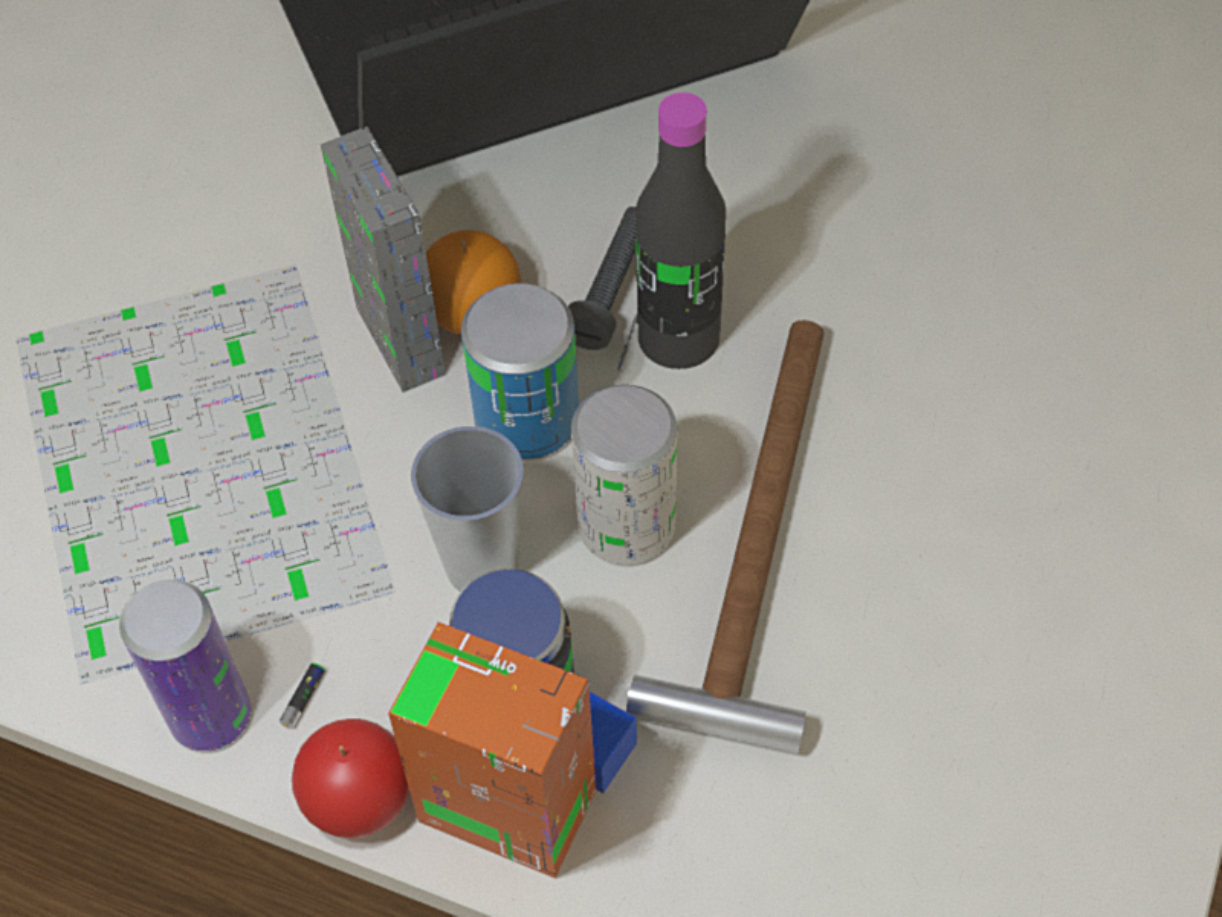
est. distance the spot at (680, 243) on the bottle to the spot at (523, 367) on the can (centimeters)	13
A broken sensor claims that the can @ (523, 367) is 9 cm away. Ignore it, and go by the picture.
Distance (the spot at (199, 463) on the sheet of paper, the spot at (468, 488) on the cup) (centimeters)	21
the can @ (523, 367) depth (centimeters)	118
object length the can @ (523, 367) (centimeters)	12
